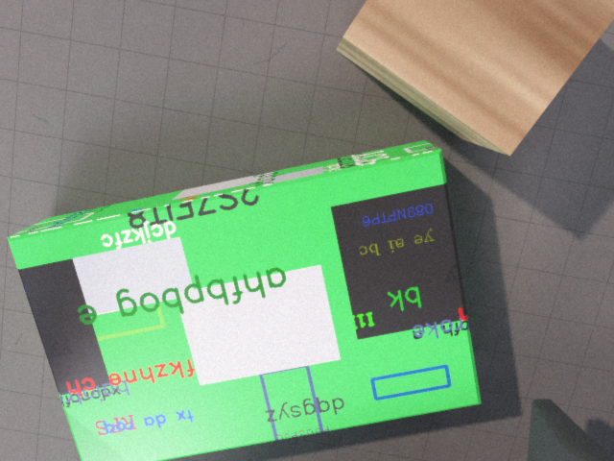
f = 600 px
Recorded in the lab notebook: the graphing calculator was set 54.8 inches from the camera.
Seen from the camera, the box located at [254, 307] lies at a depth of 5.1 inches.
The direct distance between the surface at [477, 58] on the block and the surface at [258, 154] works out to 2.3 inches.
